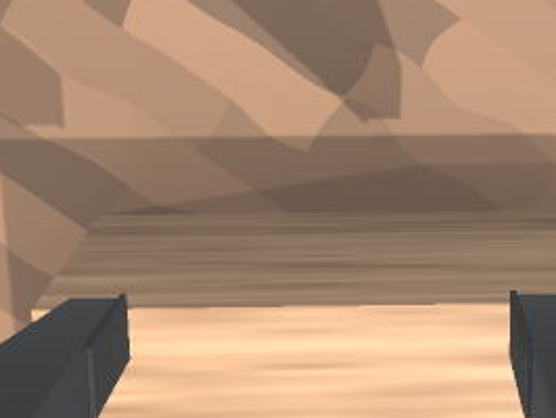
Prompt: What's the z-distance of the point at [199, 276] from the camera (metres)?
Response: 0.176 m.

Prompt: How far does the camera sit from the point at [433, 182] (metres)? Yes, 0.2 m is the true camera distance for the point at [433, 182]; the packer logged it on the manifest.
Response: 0.2 m.

